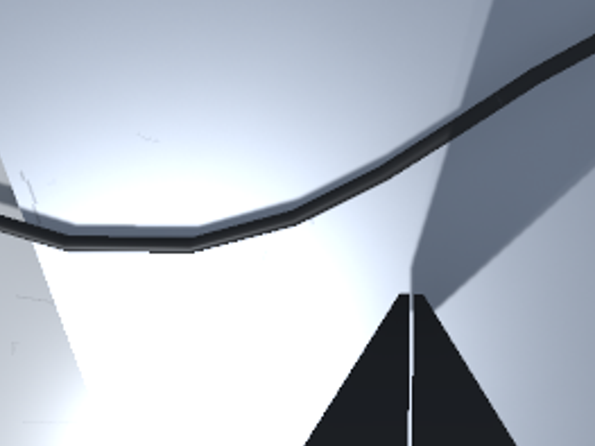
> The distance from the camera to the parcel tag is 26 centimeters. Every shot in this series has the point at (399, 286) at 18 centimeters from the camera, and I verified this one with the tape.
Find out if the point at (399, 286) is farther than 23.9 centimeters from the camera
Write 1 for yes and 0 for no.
0
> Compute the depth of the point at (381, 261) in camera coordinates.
17.8 centimeters.
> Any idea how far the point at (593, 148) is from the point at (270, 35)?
7.2 centimeters.
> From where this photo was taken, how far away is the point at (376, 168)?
16.8 centimeters.
